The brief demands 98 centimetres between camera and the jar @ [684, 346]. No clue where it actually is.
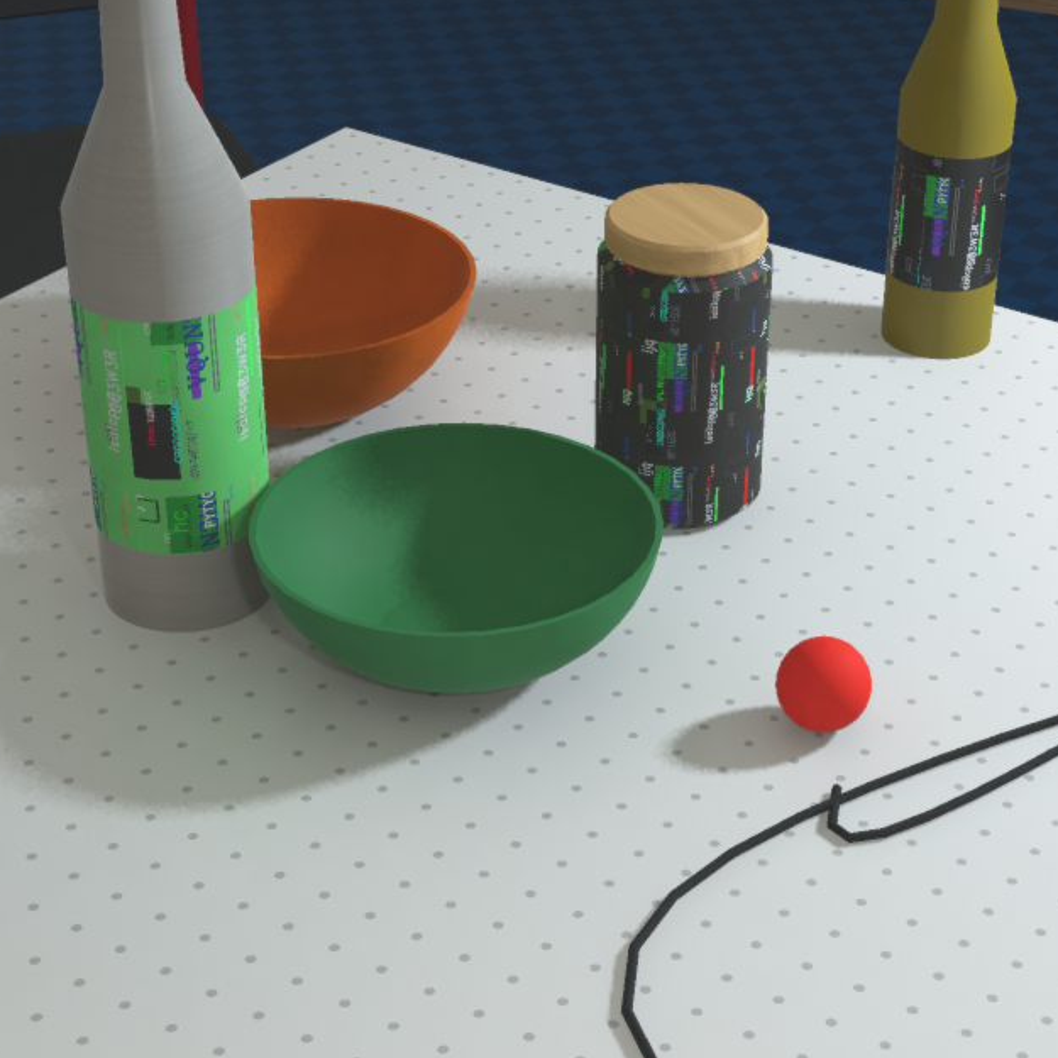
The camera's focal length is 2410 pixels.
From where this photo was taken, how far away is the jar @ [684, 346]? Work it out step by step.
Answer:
Real size: about 7.7 cm
Endpoints: (597, 351), (766, 359)
Apparent size = sqrt((766 - 597)^2 + (359 - 351)^2) = 169 px
Distance from the camera = focal length * real size / apparent size = 2410 * 7.7 / 169 = 109.8 cm
